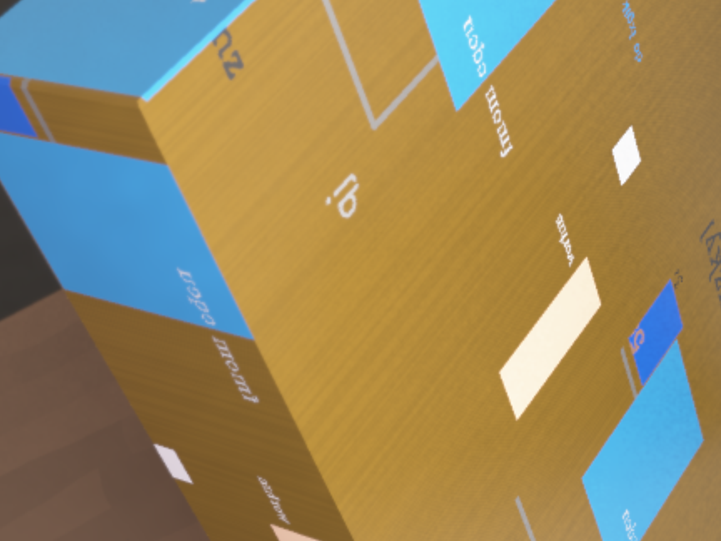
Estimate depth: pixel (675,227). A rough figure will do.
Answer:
43 cm
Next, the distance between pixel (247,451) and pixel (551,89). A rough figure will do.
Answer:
11 cm
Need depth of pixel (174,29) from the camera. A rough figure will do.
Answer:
29 cm
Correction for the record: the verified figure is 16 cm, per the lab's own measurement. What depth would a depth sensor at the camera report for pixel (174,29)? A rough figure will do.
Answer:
16 cm
